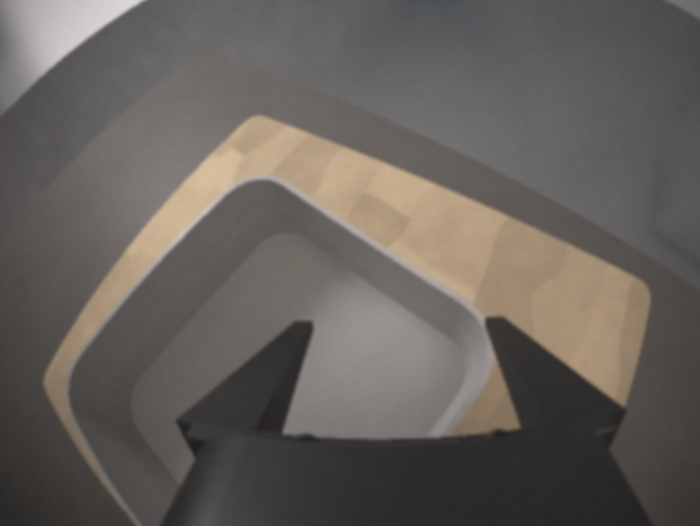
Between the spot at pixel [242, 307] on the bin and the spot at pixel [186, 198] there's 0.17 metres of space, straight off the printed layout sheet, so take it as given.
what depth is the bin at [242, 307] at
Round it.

It's 0.31 metres away.

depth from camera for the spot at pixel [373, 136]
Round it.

That's 0.39 metres.

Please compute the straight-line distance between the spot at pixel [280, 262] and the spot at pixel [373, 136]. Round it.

Straight line: 0.18 metres.

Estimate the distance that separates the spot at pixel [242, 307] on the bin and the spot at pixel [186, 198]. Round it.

I get 0.17 metres.

